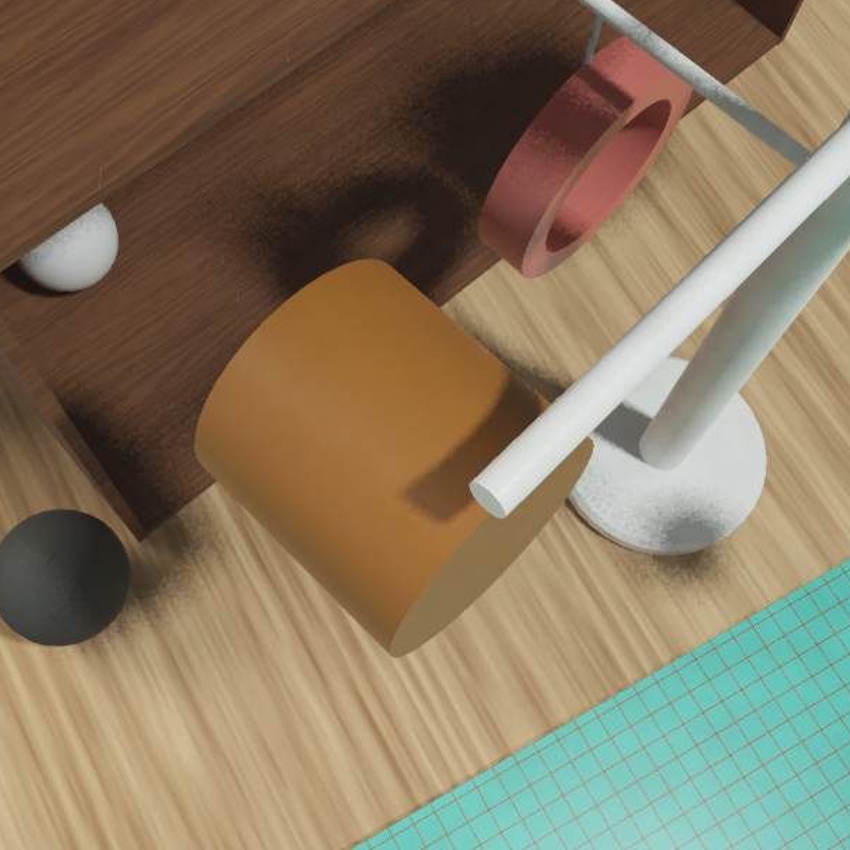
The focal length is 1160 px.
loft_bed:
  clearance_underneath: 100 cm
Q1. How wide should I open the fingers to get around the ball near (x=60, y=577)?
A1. 6 cm

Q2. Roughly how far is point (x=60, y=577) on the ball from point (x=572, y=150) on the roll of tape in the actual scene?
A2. 30 cm

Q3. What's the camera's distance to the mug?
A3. 29 cm

